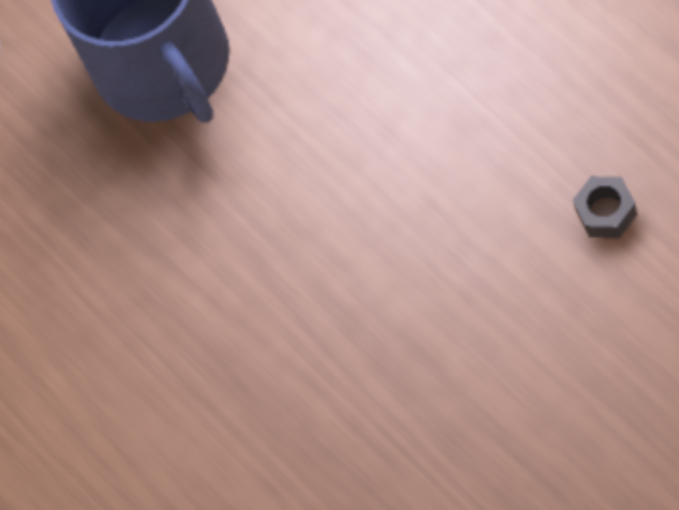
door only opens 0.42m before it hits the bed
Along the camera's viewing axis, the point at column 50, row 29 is 2.1m out.
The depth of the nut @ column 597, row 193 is 1.9m.
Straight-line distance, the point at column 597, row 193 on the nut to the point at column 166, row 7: 0.3m.
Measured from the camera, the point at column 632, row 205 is 1.9m away.
